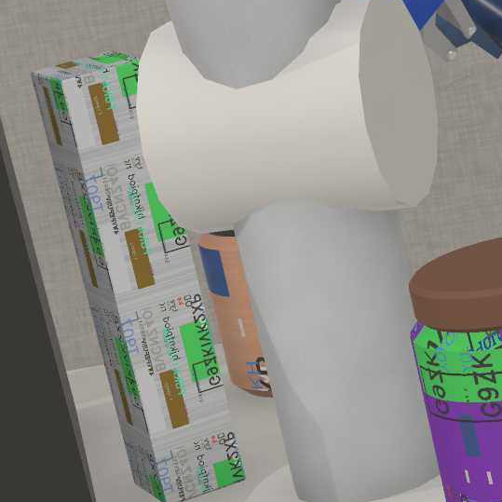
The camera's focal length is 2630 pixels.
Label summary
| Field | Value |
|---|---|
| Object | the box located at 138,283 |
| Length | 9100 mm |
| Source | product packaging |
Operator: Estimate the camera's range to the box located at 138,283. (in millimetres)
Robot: 1150 mm
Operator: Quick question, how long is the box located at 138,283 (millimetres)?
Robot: That 9100 mm doesn't fit this picture. I'd estimate 200 mm.
